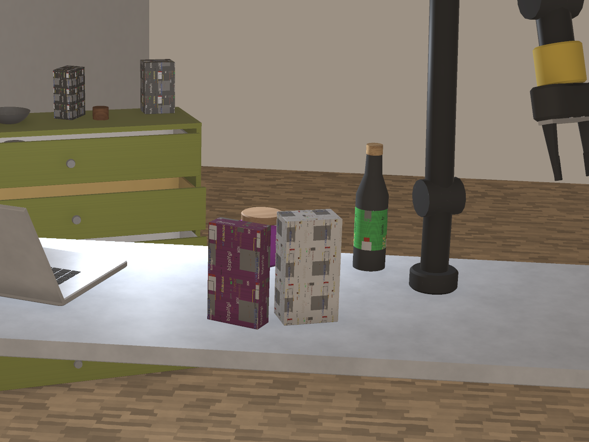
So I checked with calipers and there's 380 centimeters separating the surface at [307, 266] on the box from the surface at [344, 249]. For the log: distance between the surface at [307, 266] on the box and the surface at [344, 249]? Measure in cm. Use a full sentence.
Measured point to point, the surface at [307, 266] on the box and the surface at [344, 249] are 380 centimeters apart.
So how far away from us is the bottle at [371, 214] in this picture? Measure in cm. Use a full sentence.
Seen from the camera, the bottle at [371, 214] lies at a depth of 257 centimeters.
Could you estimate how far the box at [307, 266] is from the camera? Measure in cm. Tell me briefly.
The depth of the box at [307, 266] is 228 centimeters.
